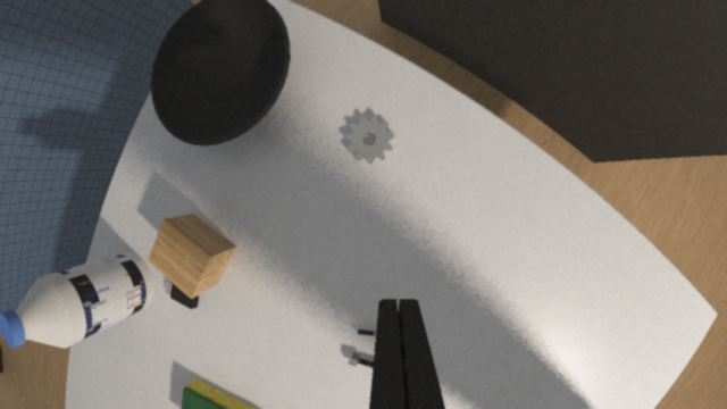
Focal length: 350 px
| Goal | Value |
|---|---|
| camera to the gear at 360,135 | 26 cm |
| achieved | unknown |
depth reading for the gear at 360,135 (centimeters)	28.6
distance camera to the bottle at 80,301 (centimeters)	22.5
